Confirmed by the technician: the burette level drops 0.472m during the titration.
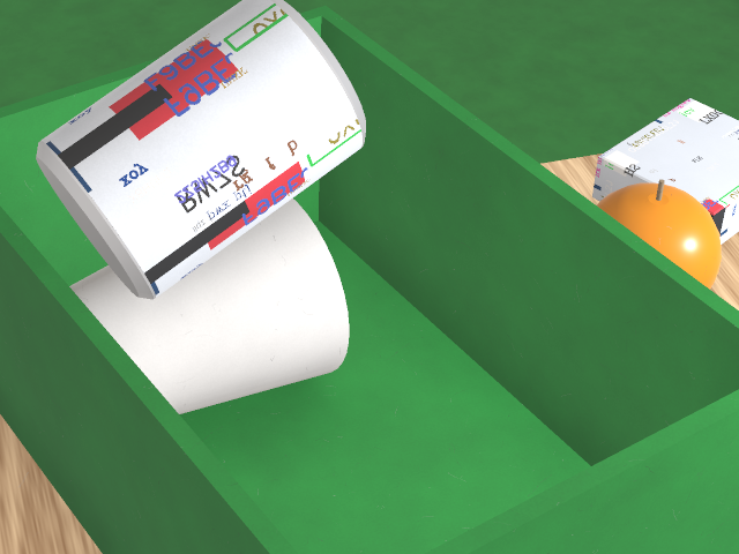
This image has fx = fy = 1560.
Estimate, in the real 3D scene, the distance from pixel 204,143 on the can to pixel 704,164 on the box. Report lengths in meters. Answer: 0.324
